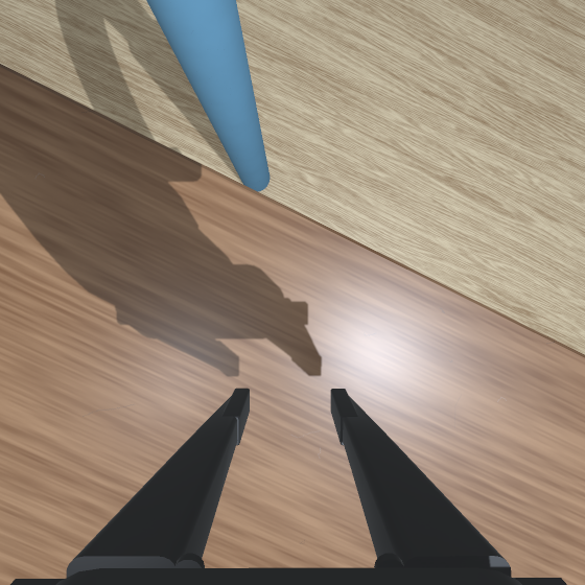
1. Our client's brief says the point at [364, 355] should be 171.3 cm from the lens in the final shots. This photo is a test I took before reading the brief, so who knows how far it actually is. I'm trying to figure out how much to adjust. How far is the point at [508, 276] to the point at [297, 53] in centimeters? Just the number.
97.5
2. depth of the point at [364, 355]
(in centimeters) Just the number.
18.7
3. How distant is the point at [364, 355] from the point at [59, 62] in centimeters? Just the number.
131.4
